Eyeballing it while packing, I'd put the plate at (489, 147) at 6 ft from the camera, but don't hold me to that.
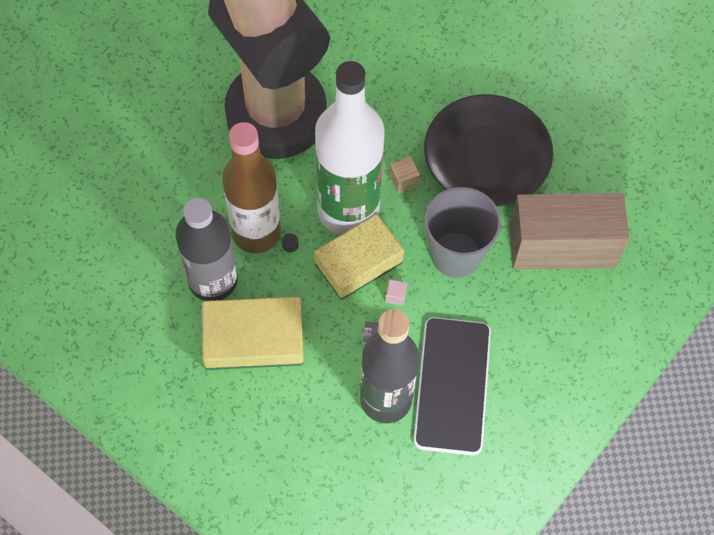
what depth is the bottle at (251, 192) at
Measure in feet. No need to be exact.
5 ft
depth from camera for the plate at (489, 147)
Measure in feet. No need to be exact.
5 ft
